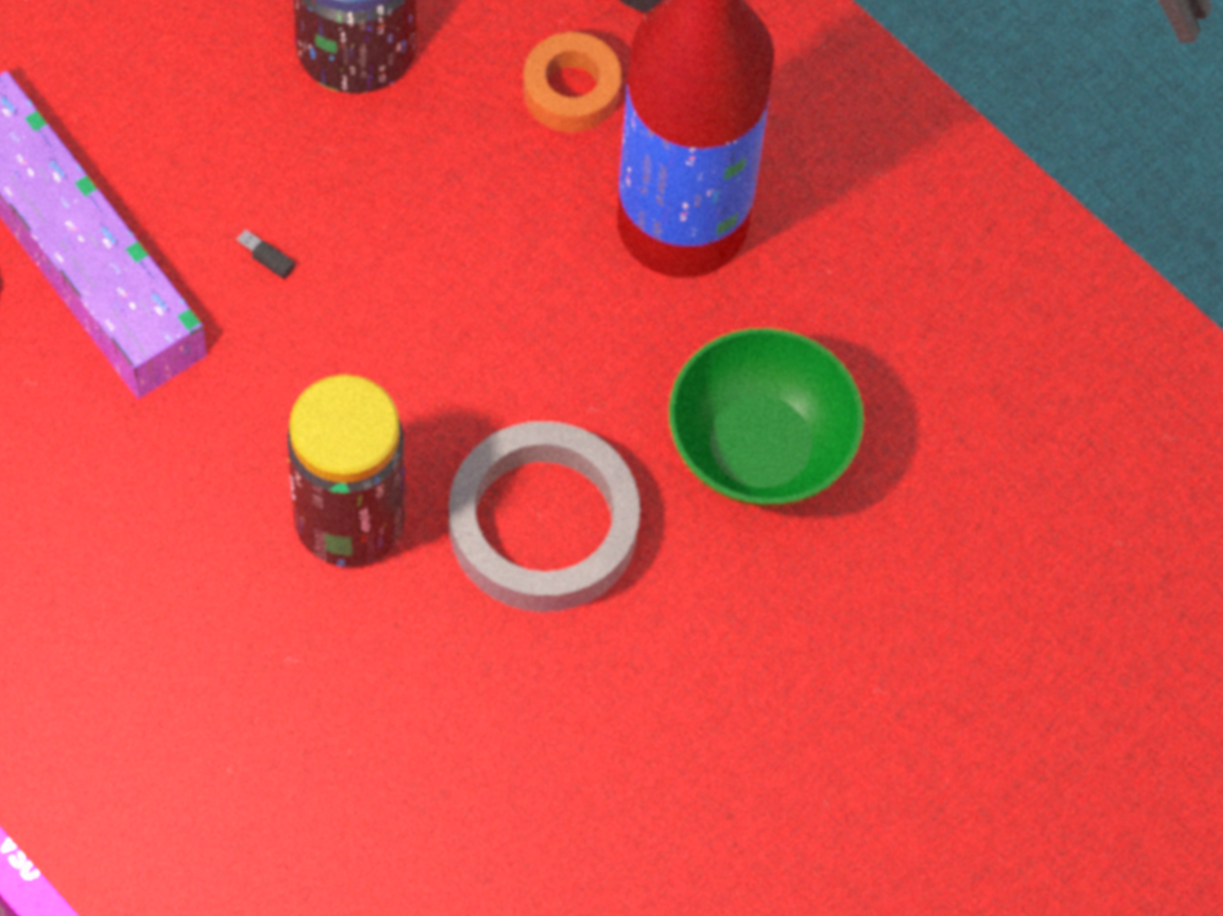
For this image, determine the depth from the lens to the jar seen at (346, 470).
About 1.99 metres.
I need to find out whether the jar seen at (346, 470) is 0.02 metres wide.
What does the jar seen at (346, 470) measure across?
About 0.06 metres across.
